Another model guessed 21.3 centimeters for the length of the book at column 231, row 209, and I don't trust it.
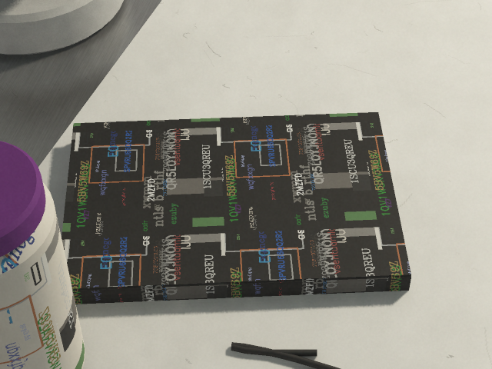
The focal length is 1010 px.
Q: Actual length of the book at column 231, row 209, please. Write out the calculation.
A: Distance from the camera ≈ 59.1 cm
Opposite edges: (63, 214), (395, 200)
Size in pixels = √((395 - 63)² + (214 - 200)²) = 332 px
Actual size = distance from the camera · size in pixels / focal length = 59.1 · 332 / 1010 = 19.4 cm
